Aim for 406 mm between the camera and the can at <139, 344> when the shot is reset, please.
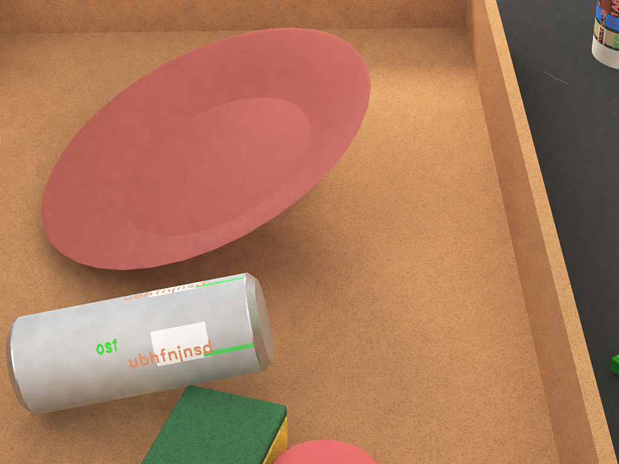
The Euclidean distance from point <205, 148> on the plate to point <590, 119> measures 289 mm.
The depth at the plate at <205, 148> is 944 mm.
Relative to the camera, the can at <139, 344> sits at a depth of 741 mm.
